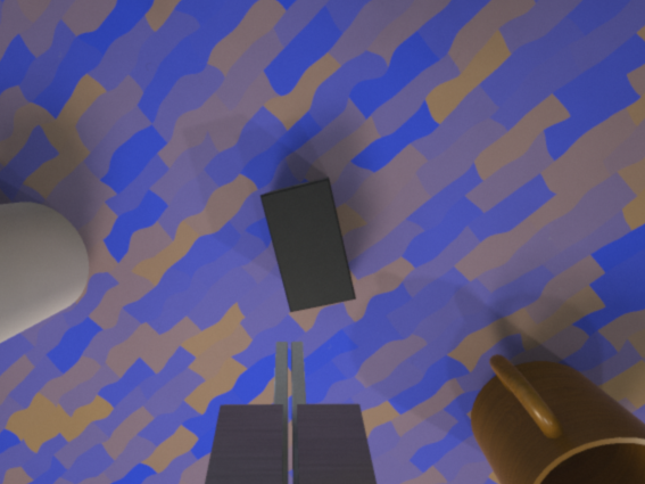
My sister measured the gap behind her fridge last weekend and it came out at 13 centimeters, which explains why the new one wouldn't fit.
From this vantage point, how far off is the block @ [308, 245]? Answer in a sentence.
The z-distance from the camera to the block @ [308, 245] is 21.3 centimeters.
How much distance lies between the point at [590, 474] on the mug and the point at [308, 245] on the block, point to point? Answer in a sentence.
The 3D distance between the point at [590, 474] on the mug and the point at [308, 245] on the block comes to 25.3 centimeters.
